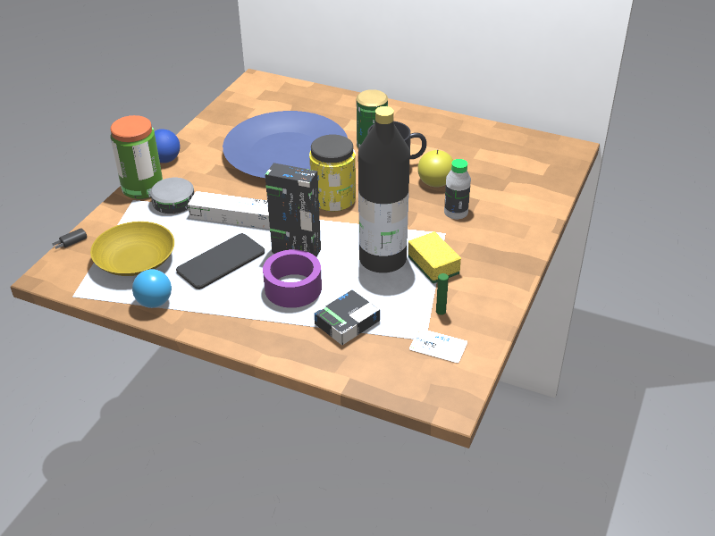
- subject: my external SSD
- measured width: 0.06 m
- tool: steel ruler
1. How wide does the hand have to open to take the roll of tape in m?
0.1
